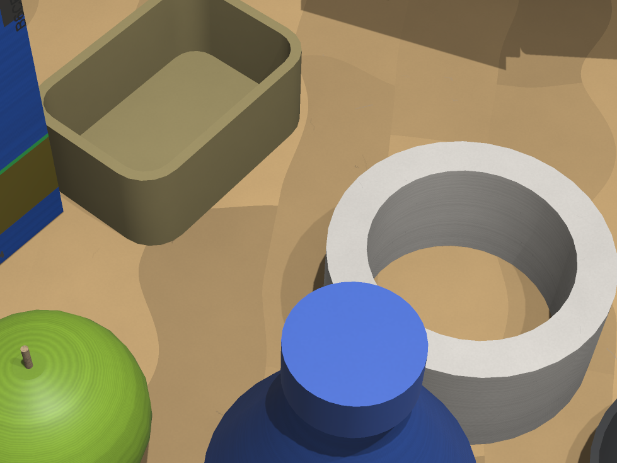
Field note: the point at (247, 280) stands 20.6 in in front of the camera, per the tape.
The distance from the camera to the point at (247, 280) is 20.6 in.
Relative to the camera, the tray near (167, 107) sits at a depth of 22.6 in.
